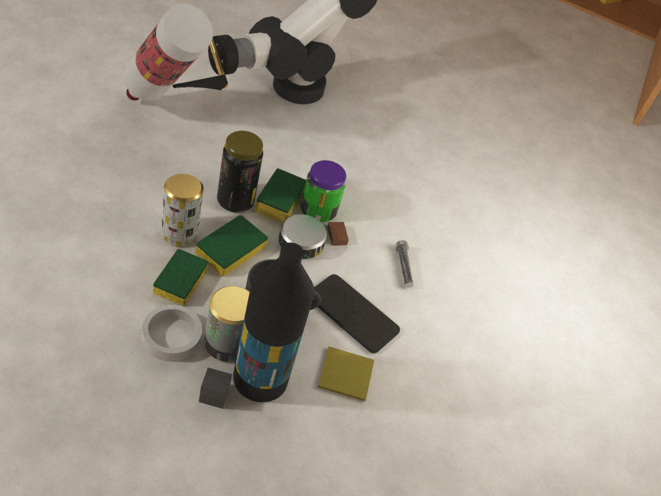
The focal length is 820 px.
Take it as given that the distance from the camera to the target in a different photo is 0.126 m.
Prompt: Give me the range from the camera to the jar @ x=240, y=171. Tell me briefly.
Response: Close to 1.431 m.

